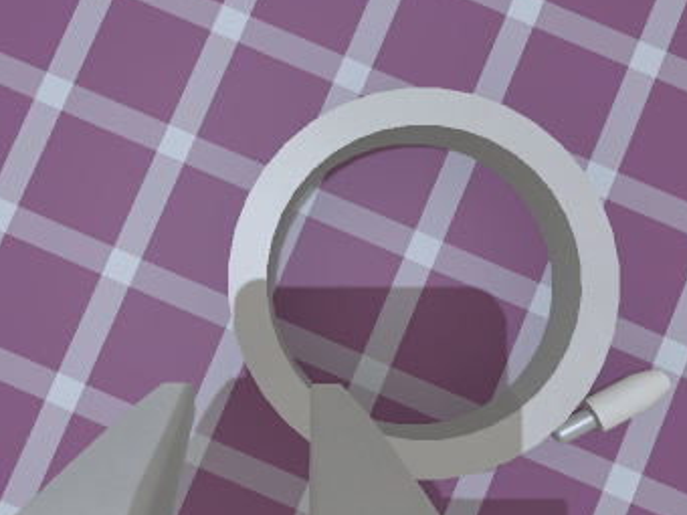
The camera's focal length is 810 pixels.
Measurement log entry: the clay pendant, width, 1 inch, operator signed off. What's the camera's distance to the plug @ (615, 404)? ~8.3 inches
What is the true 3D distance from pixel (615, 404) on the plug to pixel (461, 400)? ~1.5 inches
